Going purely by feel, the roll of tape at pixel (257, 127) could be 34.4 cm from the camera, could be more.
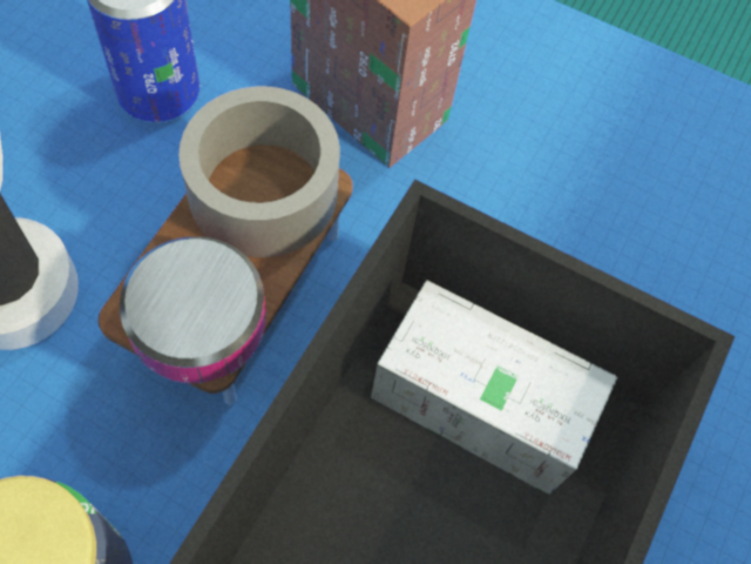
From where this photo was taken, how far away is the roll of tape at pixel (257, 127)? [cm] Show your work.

Real size ~ 9.5 cm
Edges: (182, 172), (338, 172)
Size in the image = 338 - 182 = 156 px
Focal length ~ 880 px
Distance = focal length * real size / size in the image = 880 * 9.5 / 156 = 53.6 cm
